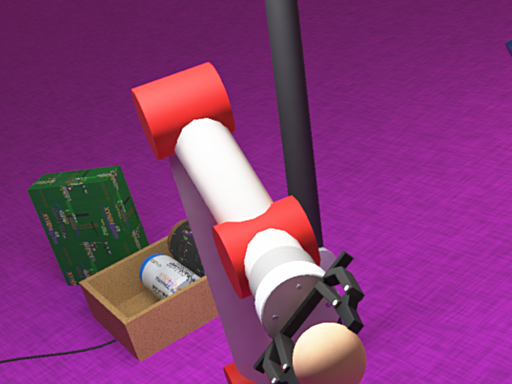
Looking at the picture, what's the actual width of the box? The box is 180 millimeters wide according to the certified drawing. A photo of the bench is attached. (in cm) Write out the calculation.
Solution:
True span ≈ 18.0 cm (from the question)
So the width is 18.0 cm.
